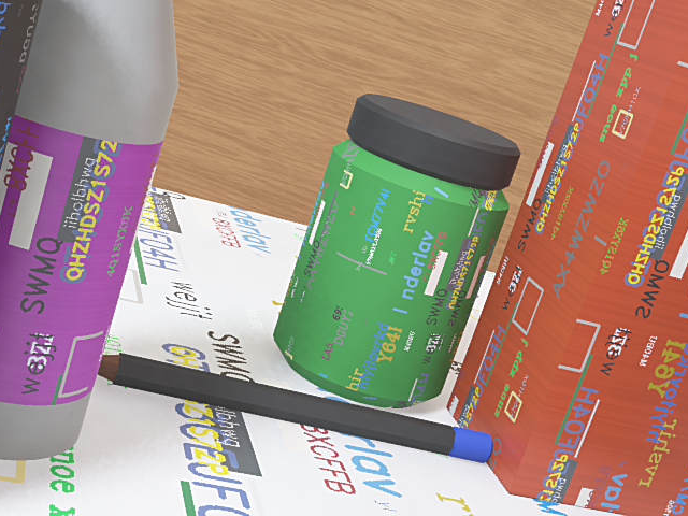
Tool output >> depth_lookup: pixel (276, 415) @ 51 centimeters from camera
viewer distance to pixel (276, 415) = 51 centimeters
